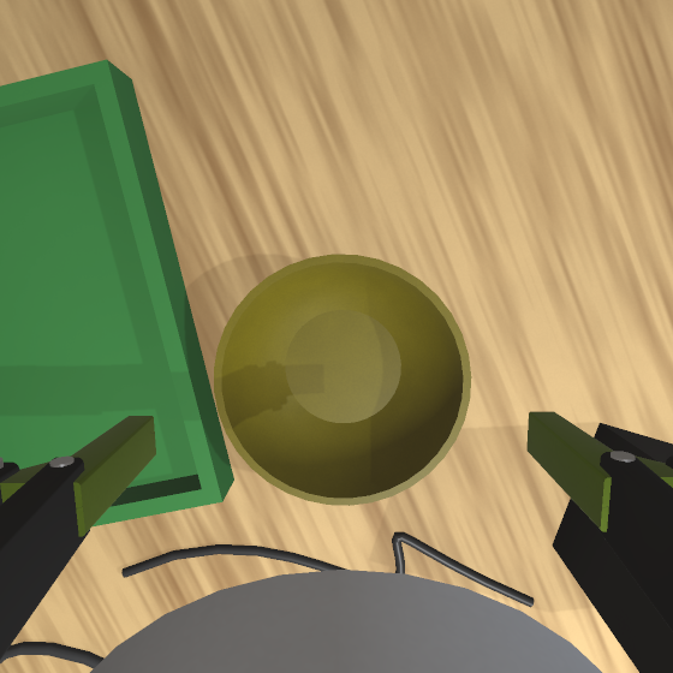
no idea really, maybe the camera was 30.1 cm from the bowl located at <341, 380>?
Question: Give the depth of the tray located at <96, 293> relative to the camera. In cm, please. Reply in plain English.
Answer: 22.3 cm or so.

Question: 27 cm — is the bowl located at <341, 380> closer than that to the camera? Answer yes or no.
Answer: yes

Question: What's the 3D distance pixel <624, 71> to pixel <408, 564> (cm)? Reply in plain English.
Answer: My estimate is 22.8 cm.

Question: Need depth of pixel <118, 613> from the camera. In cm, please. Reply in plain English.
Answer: The camera is 24.9 cm from pixel <118, 613>.

